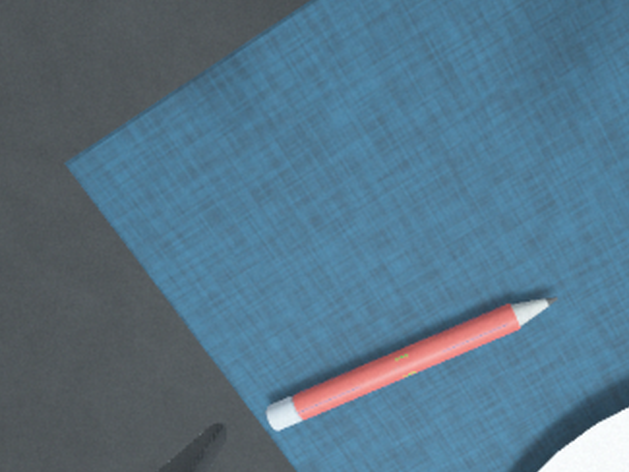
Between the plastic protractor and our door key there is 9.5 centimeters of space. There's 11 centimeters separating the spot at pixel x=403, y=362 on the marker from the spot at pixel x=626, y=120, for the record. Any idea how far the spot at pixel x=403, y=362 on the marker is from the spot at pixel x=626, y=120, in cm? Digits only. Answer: 11
